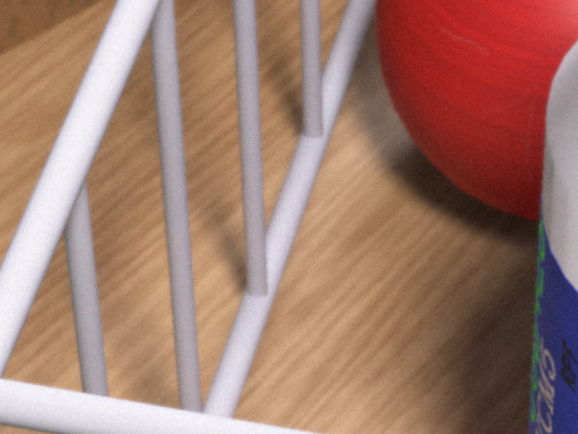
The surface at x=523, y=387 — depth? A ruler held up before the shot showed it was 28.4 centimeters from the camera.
That's given as 28.4 centimeters.
